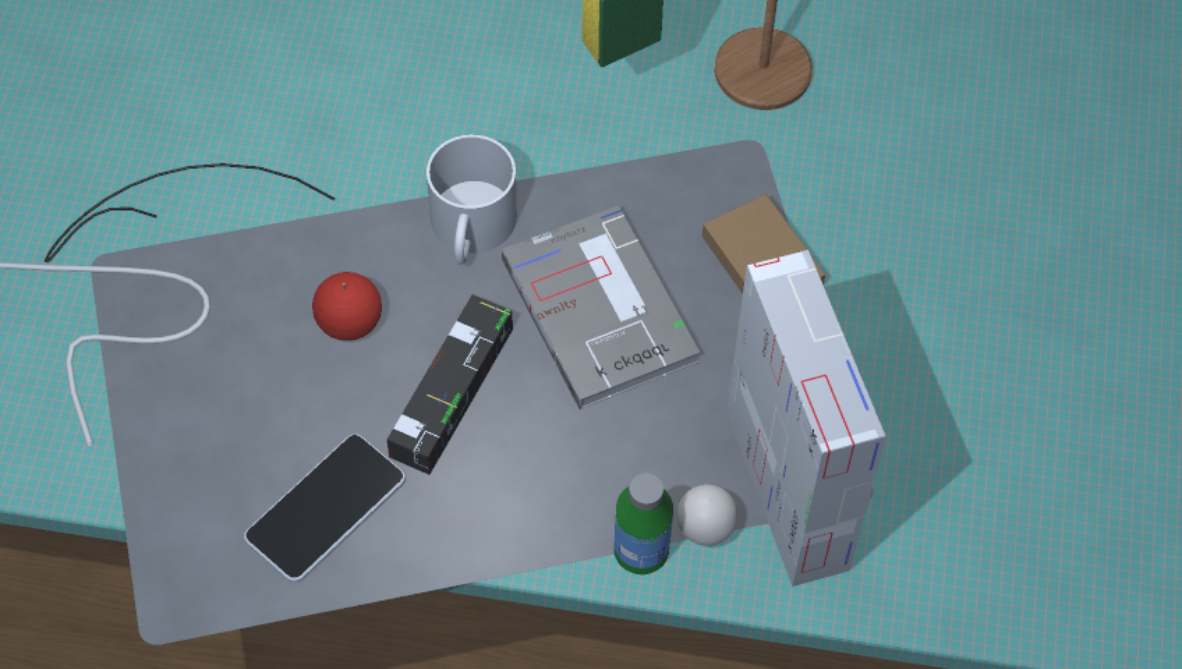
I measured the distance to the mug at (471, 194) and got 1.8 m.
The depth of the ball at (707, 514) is 1.62 m.
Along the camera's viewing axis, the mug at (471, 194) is 1.8 m out.
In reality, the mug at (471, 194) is 0.07 m wide.
